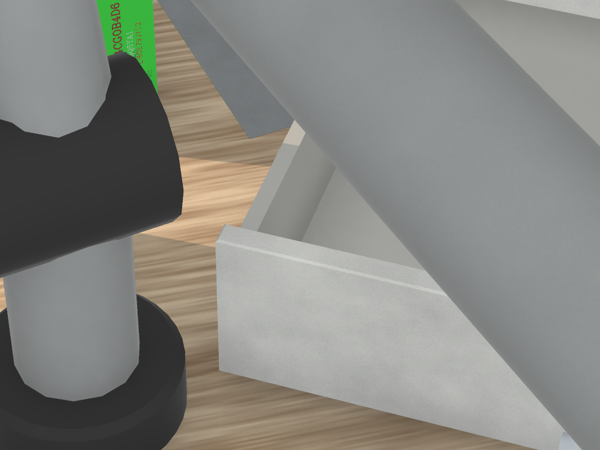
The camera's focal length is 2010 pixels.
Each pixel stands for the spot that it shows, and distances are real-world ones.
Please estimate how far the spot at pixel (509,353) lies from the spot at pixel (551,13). 0.65 m
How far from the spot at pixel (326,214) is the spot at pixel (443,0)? 0.46 m
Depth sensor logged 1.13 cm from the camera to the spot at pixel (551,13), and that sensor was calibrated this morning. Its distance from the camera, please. Roughly 1.13 m. The 1.13 cm figure must have the wrong number or unit.
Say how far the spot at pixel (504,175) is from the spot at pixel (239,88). 0.6 m
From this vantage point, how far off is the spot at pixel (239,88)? 1.1 m
